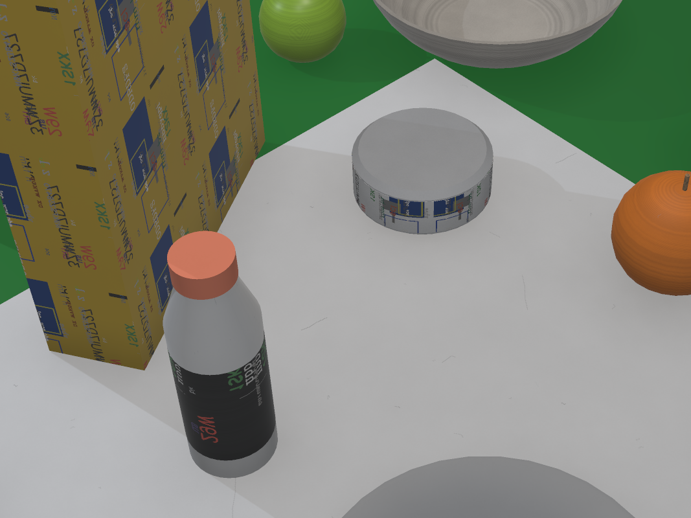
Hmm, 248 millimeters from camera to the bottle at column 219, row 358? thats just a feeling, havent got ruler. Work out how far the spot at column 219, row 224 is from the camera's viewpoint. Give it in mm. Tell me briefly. Estimated at 757 mm.
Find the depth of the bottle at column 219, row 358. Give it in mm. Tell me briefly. Depth: 566 mm.
